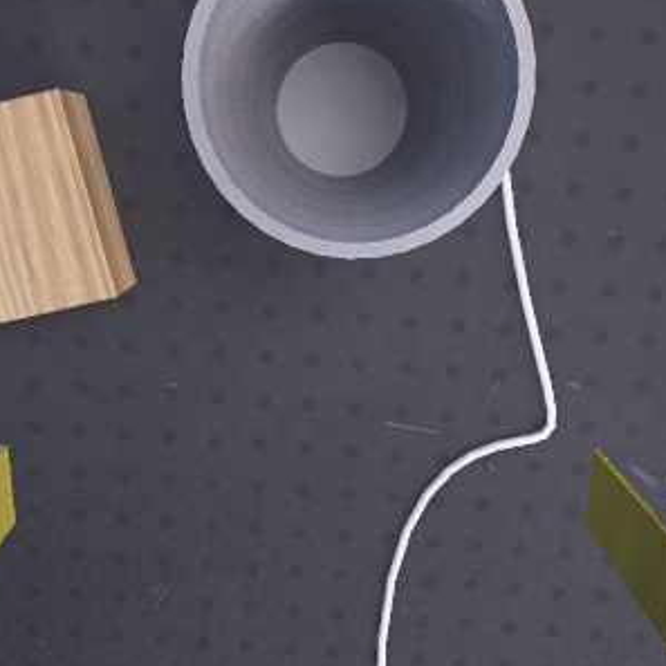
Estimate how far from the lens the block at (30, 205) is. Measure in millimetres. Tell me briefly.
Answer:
The block at (30, 205) sits about 216 millimeters away.
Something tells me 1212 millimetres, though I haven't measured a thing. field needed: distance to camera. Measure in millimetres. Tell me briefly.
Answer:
Maybe 216 millimeters.
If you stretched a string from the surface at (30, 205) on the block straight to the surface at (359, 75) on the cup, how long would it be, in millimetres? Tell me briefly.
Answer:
Around 106 millimeters, point to point.
